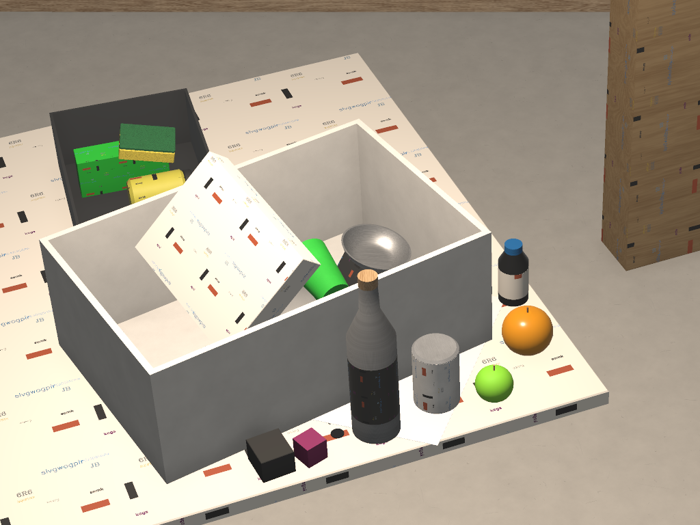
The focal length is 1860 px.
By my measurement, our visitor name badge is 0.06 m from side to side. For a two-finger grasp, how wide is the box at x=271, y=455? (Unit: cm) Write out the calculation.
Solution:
Depth ≈ 282.6 cm
Opposite edges: (251, 462), (291, 448)
Apparent span = √((291 − 251)² + (462 − 448)²) = 42 px
Real span = depth × apparent span / focal length = 282.6 × 42 / 1860 = 6.4 cm
